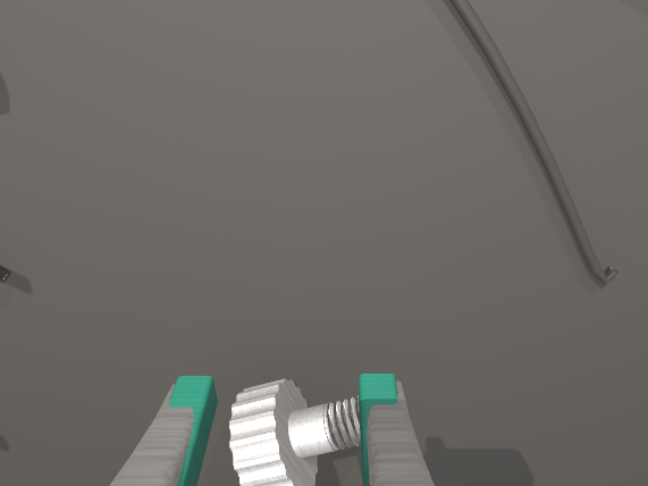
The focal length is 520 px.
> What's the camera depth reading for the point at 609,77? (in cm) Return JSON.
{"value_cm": 16.5}
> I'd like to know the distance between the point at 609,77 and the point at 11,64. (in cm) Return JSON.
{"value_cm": 19.3}
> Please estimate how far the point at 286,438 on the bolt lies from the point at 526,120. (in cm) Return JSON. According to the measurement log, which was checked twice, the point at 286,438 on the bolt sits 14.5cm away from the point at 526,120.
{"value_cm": 14.5}
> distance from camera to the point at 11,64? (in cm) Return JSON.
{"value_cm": 16.7}
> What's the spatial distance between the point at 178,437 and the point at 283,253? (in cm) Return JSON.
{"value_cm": 12.5}
